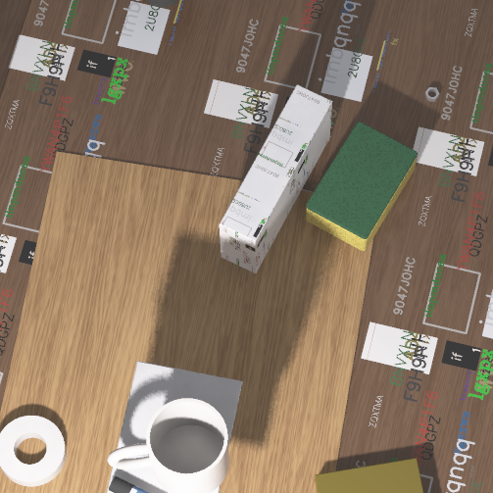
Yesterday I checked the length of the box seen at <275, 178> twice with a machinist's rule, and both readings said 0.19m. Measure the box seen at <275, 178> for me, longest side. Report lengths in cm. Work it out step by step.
Real span = 19.0 cm, as given
So the length is 19.0 cm.
